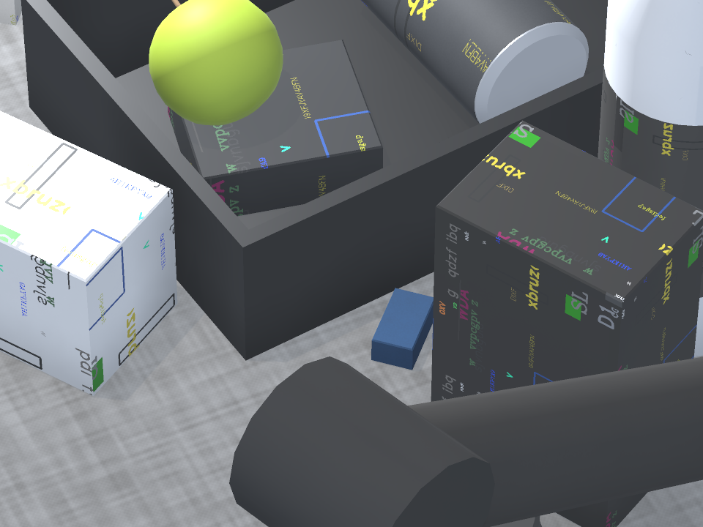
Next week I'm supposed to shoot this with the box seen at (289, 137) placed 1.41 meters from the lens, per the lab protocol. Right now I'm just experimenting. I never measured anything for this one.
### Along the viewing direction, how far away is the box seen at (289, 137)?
Roughly 1.92 meters.

